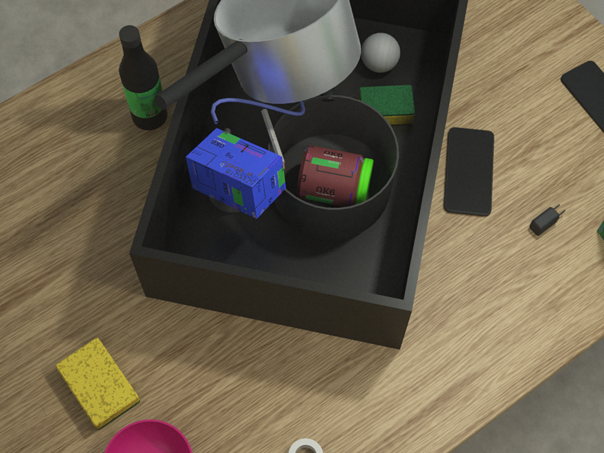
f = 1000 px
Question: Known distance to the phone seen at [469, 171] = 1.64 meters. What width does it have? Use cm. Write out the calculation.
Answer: Distance from the camera ~ 164.0 cm (given)
Endpoints: (445, 170), (492, 173)
Span in the image = sqrt((492 - 445)**2 + (173 - 170)**2) = 47 px
Physical span = distance from the camera * span in the image / focal length = 164.0 * 47 / 1000 = 7.7 cm
